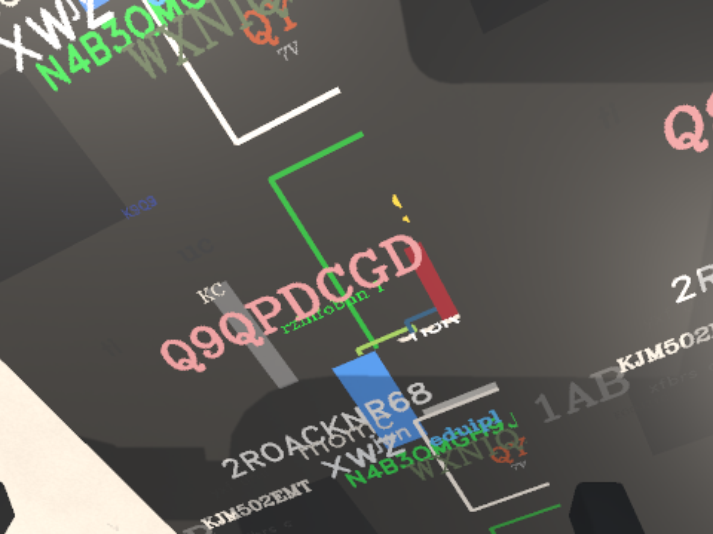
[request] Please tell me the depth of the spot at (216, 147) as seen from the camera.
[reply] 9 cm.
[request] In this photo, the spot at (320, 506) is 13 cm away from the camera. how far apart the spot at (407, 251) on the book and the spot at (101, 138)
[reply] 5 cm.
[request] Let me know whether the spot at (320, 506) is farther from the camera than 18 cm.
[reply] No.
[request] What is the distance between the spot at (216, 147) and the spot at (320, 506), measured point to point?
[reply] 8 cm.
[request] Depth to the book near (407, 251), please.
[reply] 10 cm.
